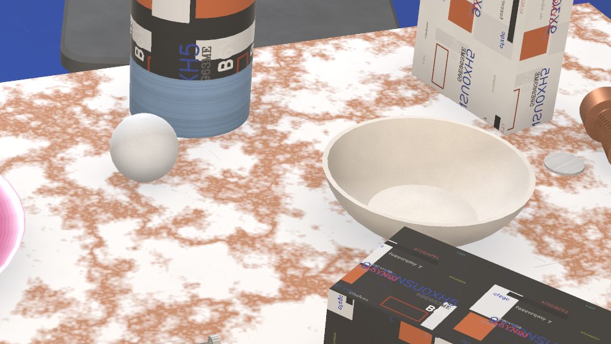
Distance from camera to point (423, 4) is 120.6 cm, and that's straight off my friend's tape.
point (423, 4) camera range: 120.6 cm
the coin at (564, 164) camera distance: 113.3 cm
